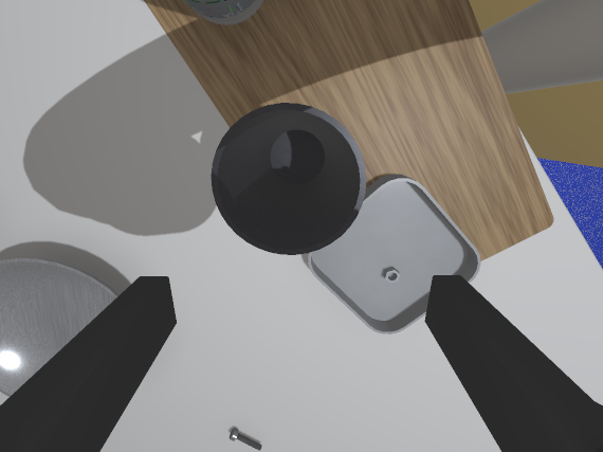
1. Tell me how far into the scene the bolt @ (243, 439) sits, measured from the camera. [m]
~0.352m
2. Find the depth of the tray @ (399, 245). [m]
~0.257m
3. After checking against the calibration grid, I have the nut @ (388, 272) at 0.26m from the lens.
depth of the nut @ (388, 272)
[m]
0.26m
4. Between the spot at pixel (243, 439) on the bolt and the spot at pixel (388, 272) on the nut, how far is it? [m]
~0.273m
